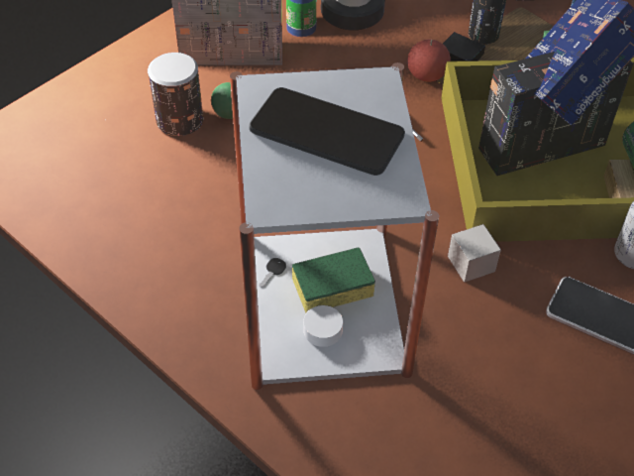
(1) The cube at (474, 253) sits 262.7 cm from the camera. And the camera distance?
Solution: 262.7 cm
